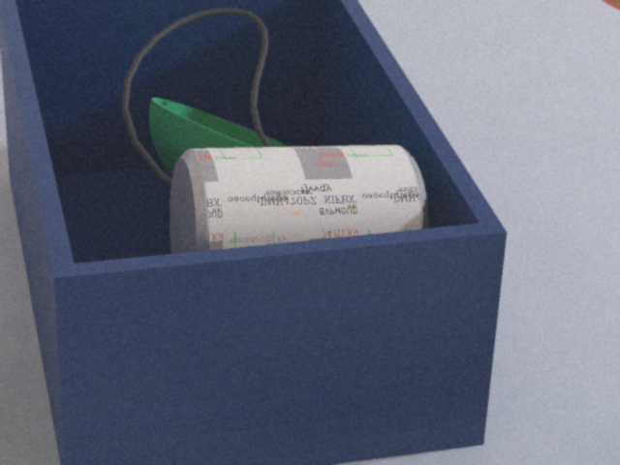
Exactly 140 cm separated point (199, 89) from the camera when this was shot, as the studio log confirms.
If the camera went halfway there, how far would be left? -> 70 cm
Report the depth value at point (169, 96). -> ~139.7 cm
